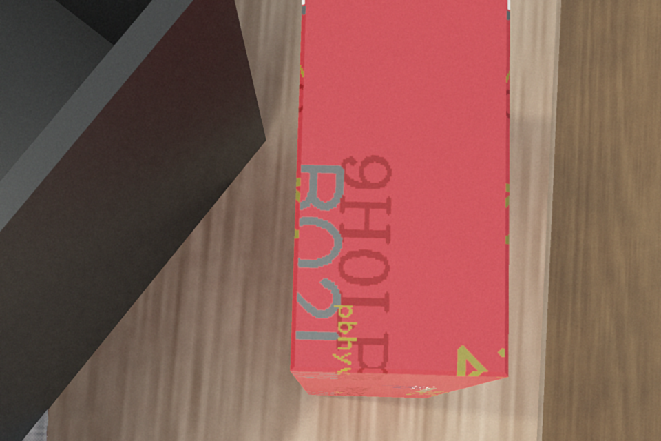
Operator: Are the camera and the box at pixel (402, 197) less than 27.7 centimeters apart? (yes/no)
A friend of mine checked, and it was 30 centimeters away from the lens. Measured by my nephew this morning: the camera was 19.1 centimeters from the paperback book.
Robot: No
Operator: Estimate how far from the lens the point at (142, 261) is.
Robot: 51.1 centimeters
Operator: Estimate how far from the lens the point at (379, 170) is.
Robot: 30.1 centimeters
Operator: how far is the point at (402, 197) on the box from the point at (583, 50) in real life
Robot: 122.2 centimeters
